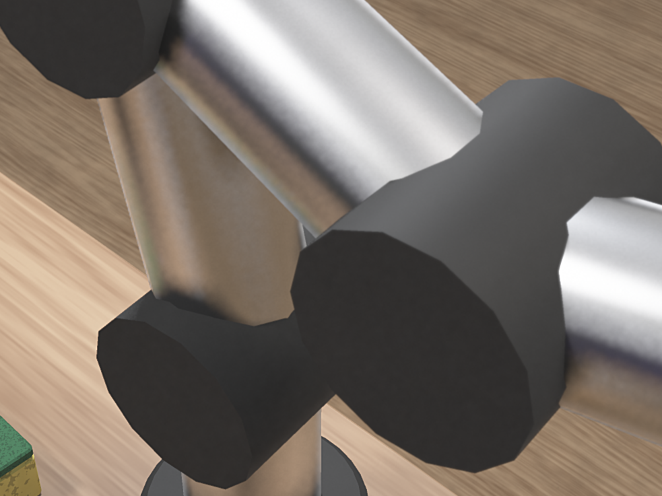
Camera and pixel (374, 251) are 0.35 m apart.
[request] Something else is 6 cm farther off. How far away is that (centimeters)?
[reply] 41
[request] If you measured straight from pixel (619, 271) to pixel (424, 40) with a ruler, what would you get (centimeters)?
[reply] 232.1
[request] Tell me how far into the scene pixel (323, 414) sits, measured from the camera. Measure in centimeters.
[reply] 69.5
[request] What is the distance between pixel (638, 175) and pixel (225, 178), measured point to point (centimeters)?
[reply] 14.8
